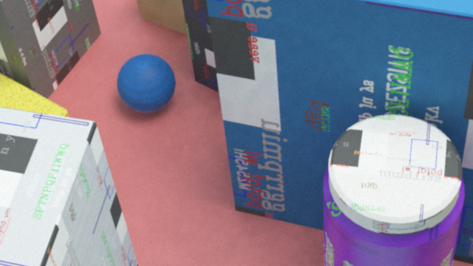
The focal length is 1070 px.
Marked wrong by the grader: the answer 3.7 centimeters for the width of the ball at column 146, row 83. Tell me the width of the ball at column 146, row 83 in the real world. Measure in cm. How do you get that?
Depth ≈ 71.4 cm
Endpoints: (116, 83), (175, 83)
Size in the image = 175 − 116 = 59 px
True size = depth × size in the image ÷ focal length = 71.4 × 59 ÷ 1070 = 3.9 cm
